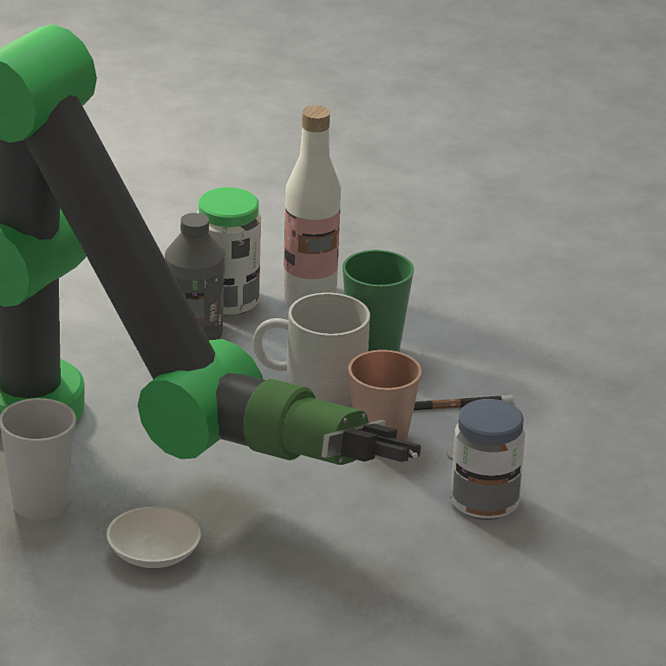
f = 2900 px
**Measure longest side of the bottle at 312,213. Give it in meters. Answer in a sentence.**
My estimate is 0.22 m.

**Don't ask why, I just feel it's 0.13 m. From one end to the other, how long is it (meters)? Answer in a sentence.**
It's about 0.22 m long.

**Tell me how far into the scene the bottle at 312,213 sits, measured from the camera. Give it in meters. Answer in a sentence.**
It's about 3.14 m away.

